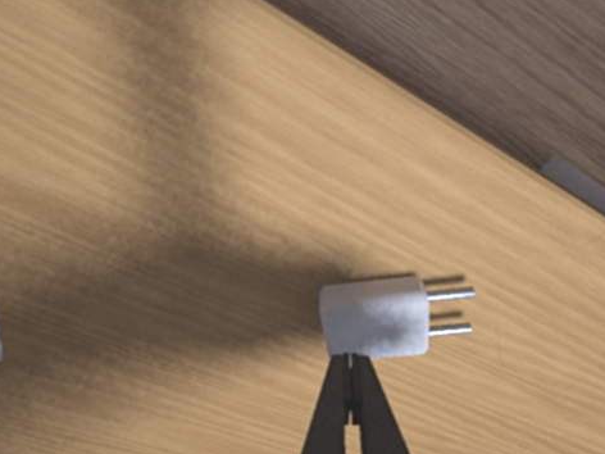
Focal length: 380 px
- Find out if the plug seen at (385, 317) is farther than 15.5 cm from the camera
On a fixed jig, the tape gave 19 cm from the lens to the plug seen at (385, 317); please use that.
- yes
